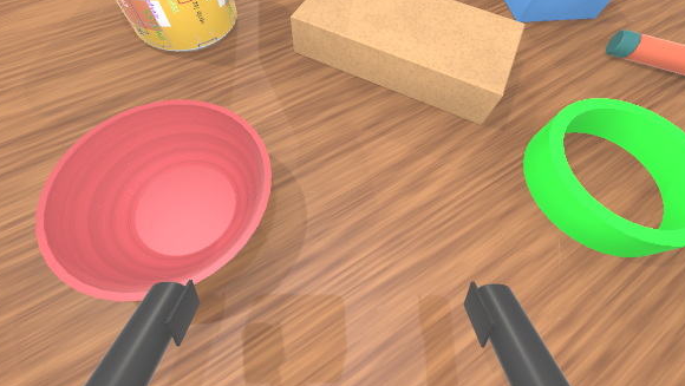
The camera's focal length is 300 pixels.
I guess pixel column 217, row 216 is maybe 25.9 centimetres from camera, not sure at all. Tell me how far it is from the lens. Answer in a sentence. Pixel column 217, row 216 is at a depth of 15.8 centimetres.
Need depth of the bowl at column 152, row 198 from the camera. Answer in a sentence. In camera coordinates, the bowl at column 152, row 198 has a depth of 16 centimetres.
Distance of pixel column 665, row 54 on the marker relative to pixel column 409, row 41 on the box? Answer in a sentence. A straight line from pixel column 409, row 41 on the box to pixel column 665, row 54 on the marker would be 19.7 centimetres long.
